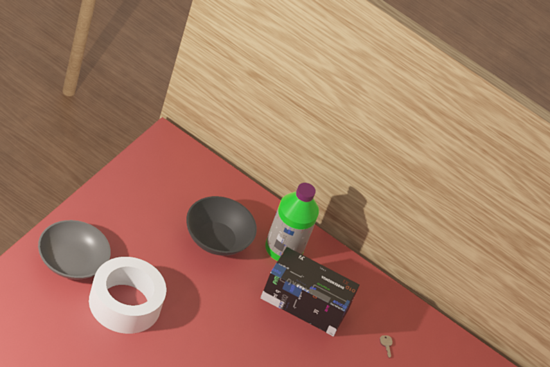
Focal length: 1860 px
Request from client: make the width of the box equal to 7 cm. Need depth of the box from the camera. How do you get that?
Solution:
True size ≈ 9.2 cm
Edge pixels: (296, 316), (322, 265)
Size in the image = sqrt((322 - 296)^2 + (316 - 265)^2) = 57 px
Distance from the camera = focal length * true size / size in the image = 1860 * 9.2 / 57 = 300.2 cm
